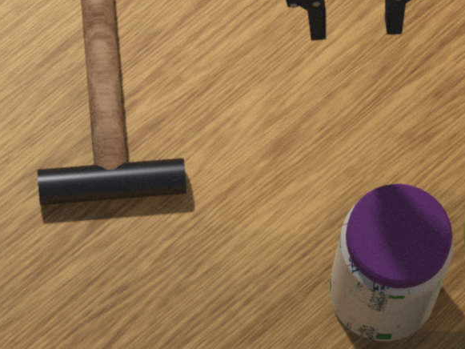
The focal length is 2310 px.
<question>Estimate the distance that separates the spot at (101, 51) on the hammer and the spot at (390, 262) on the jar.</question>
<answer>The distance is about 0.31 meters.</answer>
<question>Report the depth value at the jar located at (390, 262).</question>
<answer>Its depth is about 1.58 meters.</answer>
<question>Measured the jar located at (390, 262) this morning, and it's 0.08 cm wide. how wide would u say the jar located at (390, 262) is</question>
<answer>I think there's been a mix-up: it looks like 0.08 meters, not 0.08 cm.</answer>
